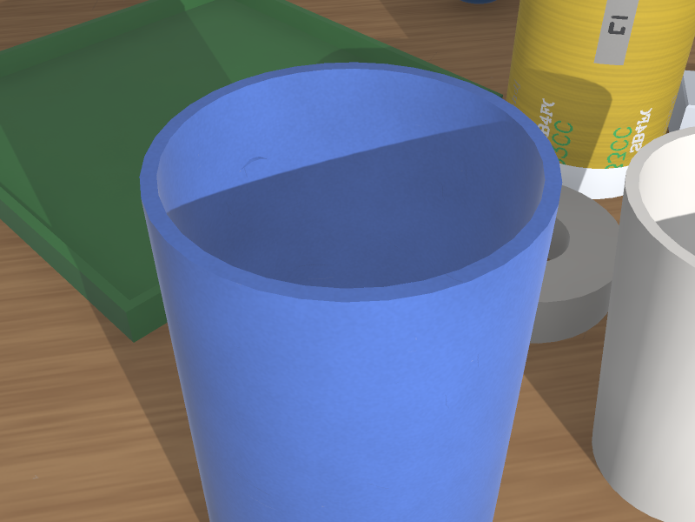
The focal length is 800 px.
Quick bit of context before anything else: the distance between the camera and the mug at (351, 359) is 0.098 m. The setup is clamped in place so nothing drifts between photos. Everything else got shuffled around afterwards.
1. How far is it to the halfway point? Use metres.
Going by the figure you gave, it's 0.049 m.
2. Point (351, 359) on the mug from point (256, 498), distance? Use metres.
0.039 m
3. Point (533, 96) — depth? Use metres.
Depth: 0.243 m.
